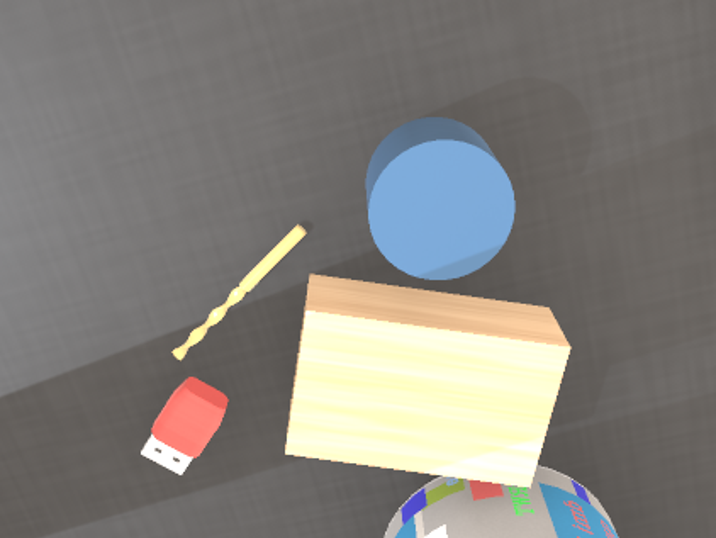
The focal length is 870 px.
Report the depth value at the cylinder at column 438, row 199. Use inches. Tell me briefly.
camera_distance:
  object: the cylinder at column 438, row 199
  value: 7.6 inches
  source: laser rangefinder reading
7.6 inches.
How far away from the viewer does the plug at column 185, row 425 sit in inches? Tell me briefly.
It's 9 inches away.
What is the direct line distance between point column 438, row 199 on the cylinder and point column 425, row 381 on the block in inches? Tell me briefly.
Straight line: 1.8 inches.
